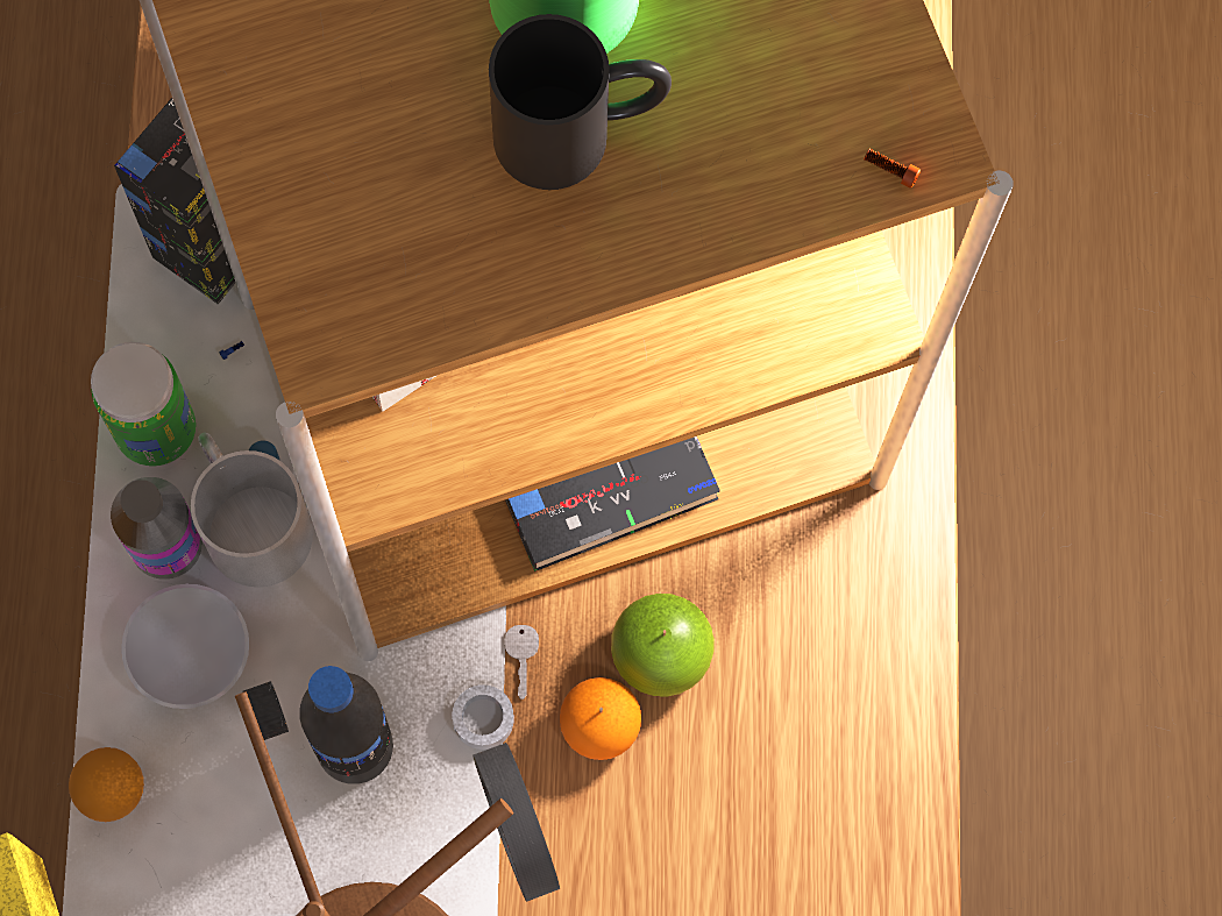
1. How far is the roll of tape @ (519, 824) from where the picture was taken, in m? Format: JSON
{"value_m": 1.76}
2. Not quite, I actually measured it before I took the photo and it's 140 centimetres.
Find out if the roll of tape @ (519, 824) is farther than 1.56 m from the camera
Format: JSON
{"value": false}
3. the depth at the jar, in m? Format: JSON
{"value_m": 1.62}
